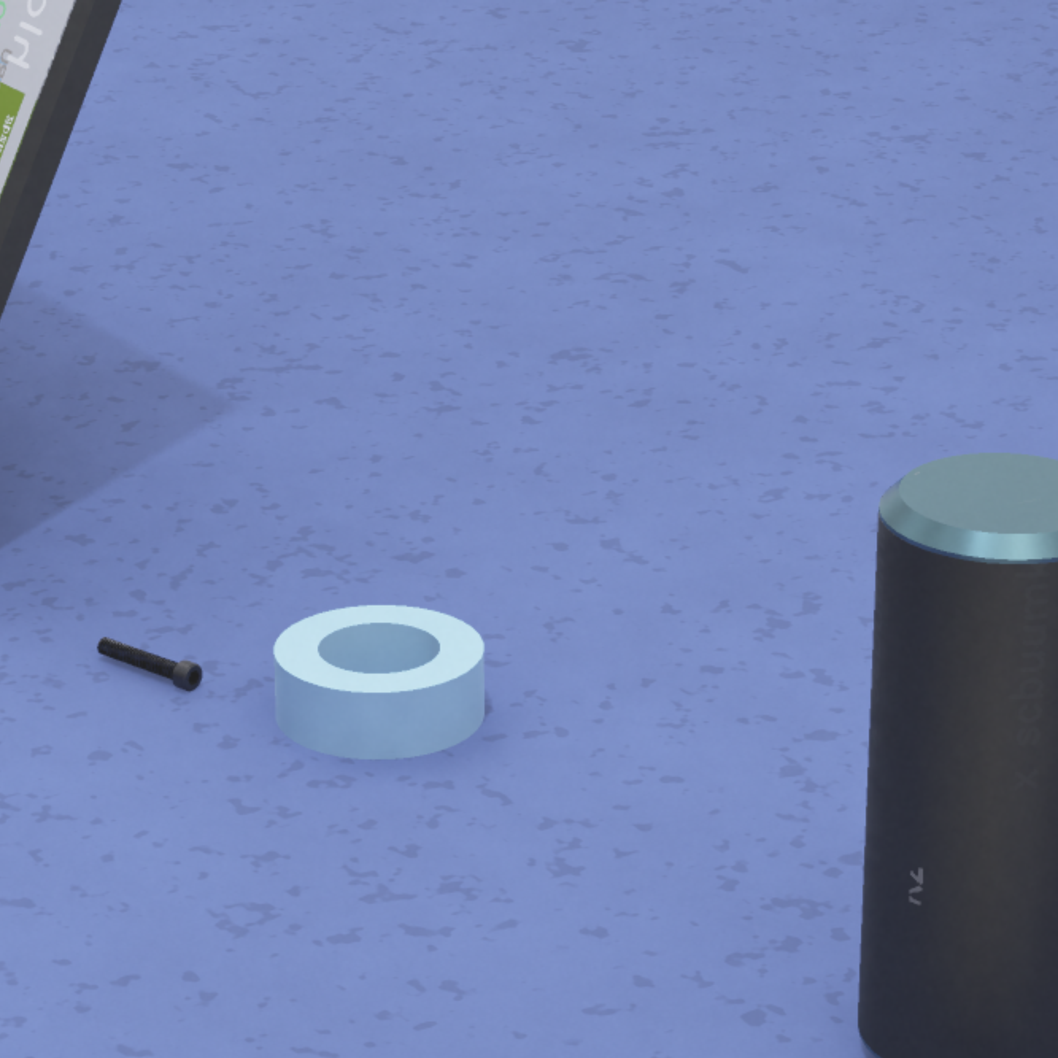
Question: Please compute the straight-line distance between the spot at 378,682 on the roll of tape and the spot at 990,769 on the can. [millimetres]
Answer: Roughly 232 mm.

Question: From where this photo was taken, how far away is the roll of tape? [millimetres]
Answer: Approximately 1054 mm.

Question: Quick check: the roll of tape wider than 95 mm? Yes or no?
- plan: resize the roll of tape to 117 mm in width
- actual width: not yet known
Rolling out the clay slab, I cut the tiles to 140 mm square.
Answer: no

